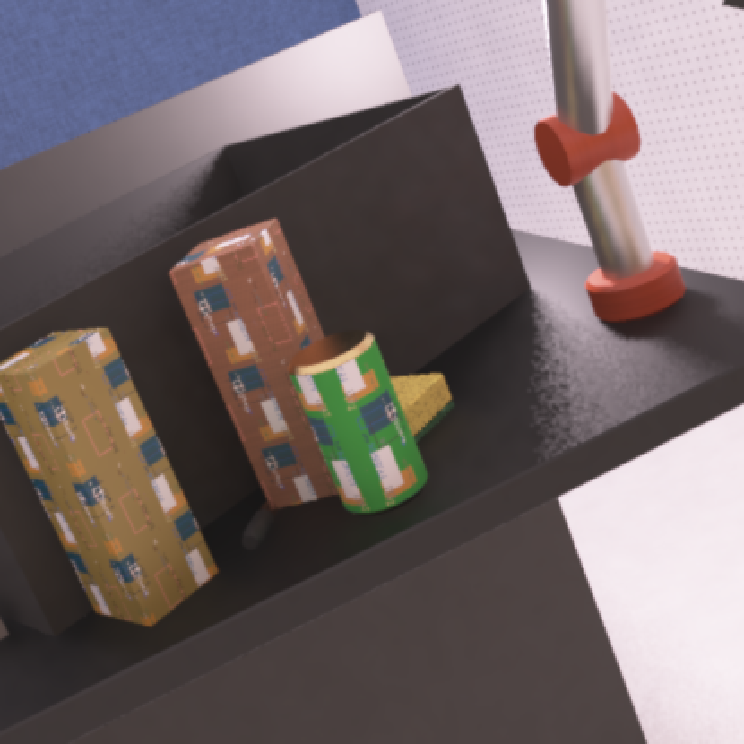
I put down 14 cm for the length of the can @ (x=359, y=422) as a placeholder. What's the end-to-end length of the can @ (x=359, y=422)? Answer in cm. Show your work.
Distance ≈ 84.0 cm
Opposite edges: (324, 337), (393, 509)
Apparent span = √((393 − 324)² + (509 − 337)²) = 185 px
Focal length ≈ 1170 px
Physical span = distance × apparent span ÷ focal length = 84.0 × 185 ÷ 1170 = 13.3 cm
